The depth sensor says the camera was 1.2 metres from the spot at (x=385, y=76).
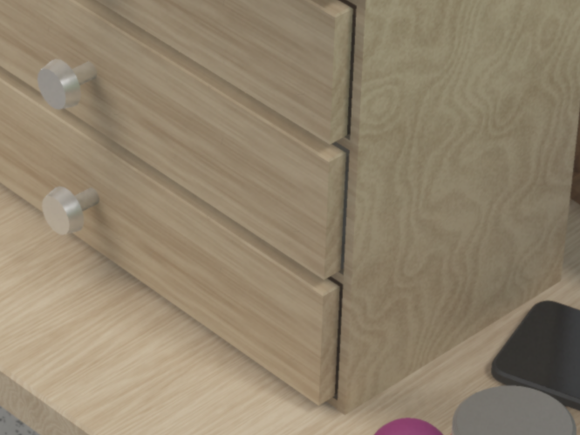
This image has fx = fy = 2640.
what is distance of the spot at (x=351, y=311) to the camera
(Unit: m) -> Approx. 1.27 metres.
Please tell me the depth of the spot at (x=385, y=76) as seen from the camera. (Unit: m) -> 1.2 metres.
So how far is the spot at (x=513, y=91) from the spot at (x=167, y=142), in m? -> Approx. 0.17 metres.
